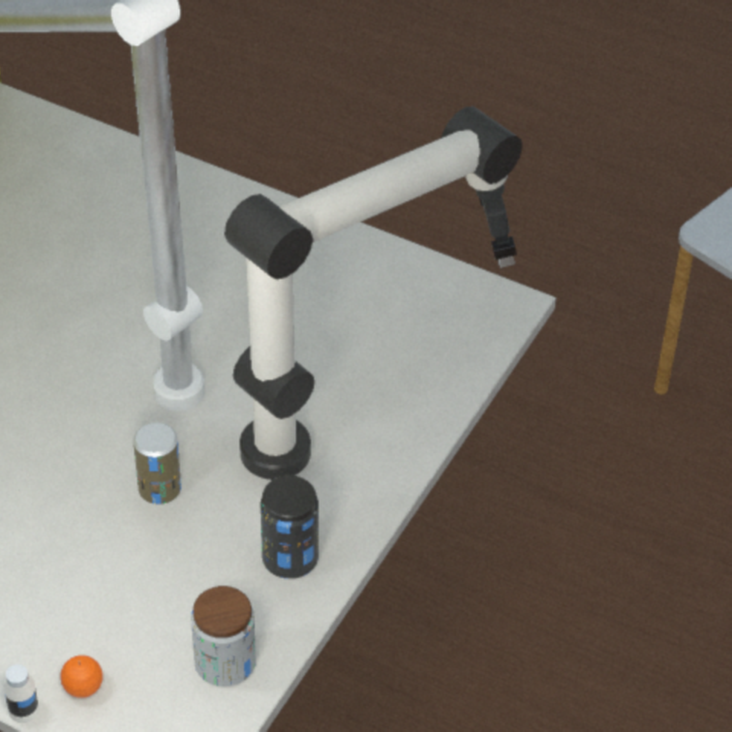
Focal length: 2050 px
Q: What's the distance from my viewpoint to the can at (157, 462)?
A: 303 centimetres
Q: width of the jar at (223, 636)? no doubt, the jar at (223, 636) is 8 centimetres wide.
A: 8 centimetres
